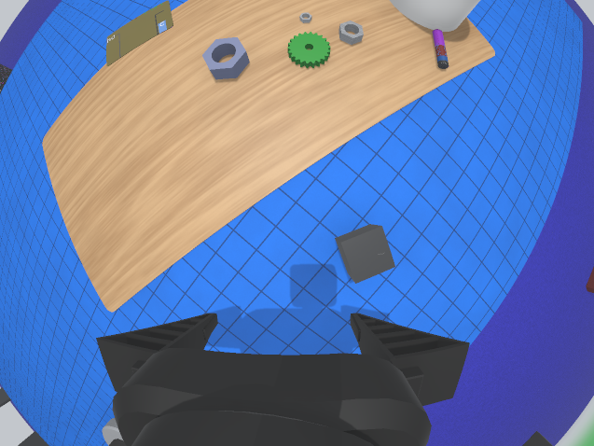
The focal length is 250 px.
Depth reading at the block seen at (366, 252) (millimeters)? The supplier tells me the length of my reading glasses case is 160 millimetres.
Roughly 157 millimetres
